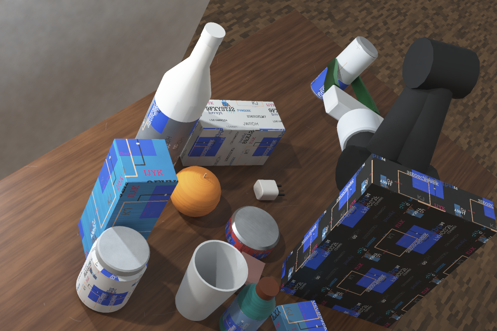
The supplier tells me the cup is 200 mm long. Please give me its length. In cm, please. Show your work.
Actual size ≈ 20.0 cm (as stated)
There's nothing to calculate: the length is 20.0 cm.
